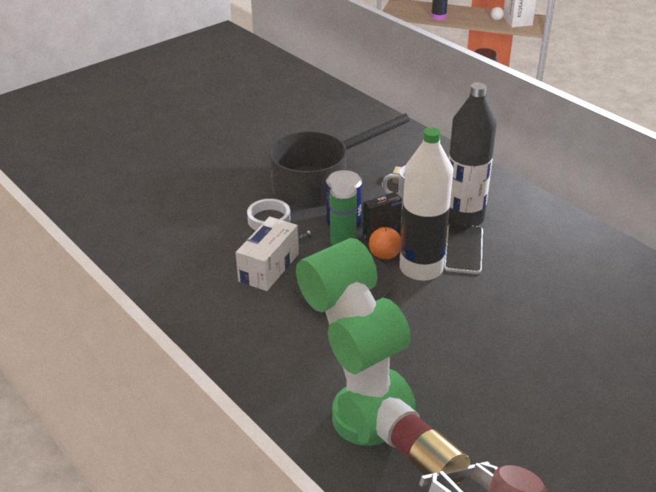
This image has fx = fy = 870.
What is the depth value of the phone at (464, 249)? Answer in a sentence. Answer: Seen from the camera, the phone at (464, 249) lies at a depth of 5.8 ft.
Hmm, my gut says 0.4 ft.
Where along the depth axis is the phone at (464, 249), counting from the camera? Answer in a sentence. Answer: The camera is separated from the phone at (464, 249) by 5.8 ft.
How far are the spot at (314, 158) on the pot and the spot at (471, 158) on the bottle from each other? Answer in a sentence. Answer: Measured in 3D, the distance from the spot at (314, 158) on the pot to the spot at (471, 158) on the bottle is 1.4 ft.
